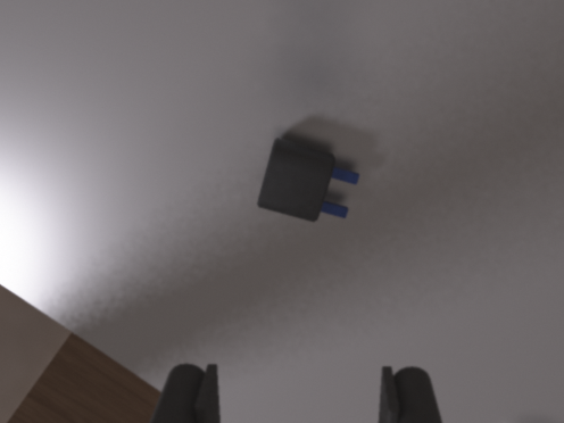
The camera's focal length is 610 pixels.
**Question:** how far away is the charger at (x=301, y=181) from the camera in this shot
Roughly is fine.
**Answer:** It's 34 centimeters away.

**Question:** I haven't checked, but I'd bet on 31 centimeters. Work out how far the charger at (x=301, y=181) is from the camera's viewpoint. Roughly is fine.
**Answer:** Approximately 34 centimeters.

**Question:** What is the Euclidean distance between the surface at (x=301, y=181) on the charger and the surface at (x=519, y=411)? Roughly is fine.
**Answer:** 24 centimeters or so.

